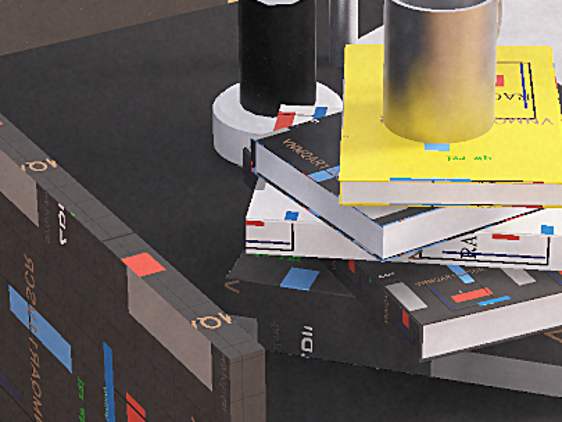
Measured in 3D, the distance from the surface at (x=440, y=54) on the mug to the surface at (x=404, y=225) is 0.1 m.
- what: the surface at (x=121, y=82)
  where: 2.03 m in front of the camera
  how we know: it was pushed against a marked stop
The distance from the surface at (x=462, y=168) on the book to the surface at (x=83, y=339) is 0.26 m.
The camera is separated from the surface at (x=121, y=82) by 2.03 m.
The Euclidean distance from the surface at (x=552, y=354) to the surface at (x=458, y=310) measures 0.08 m.
